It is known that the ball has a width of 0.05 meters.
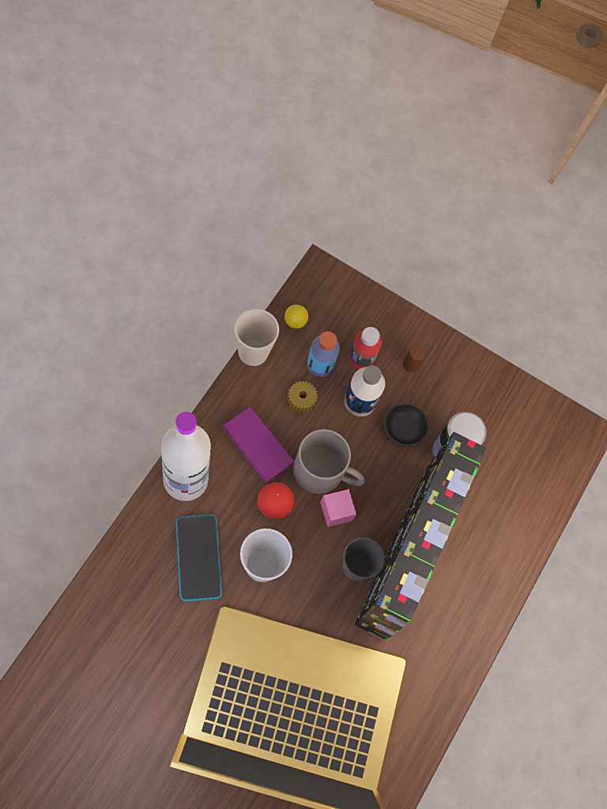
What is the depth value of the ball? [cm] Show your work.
Real size ≈ 5.0 cm (as stated)
Edges: (288, 308), (304, 324)
Size in the image = √((304 - 288)² + (324 - 308)²) = 23 px
Focal length ≈ 1050 px
Distance from the camera = focal length × real size / size in the image = 1050 × 5.0 / 23 = 228.3 cm
